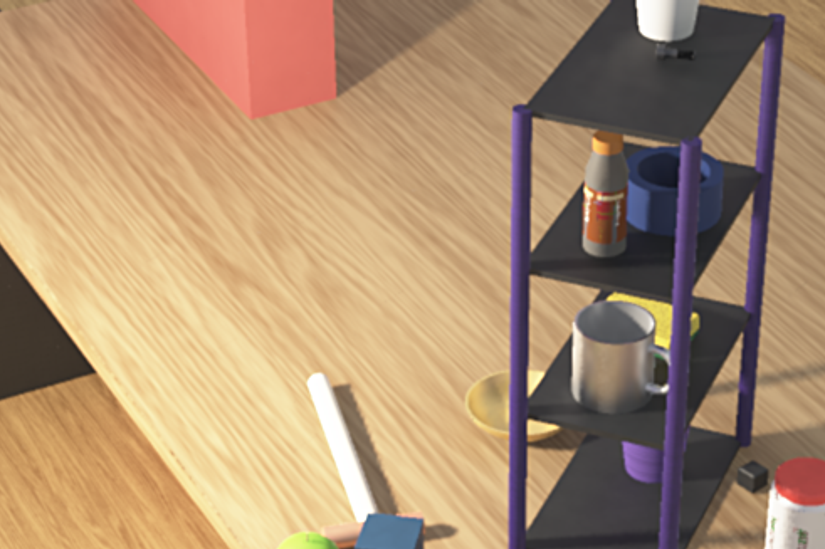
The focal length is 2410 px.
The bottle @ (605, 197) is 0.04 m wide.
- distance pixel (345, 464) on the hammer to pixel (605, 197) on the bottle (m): 0.48
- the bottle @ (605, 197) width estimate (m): 0.04
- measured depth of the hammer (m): 2.59
